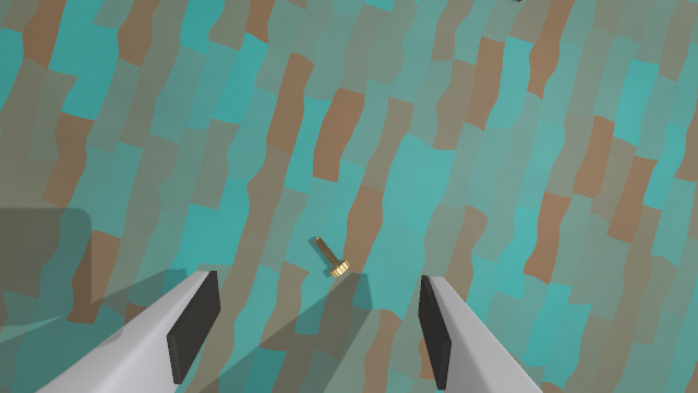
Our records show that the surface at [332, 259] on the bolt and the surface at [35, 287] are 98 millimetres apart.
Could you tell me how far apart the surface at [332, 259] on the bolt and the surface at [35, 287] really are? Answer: Straight line: 98 millimetres.
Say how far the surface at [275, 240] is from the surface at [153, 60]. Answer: It comes to 73 millimetres.
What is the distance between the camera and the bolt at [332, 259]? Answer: That's 128 millimetres.
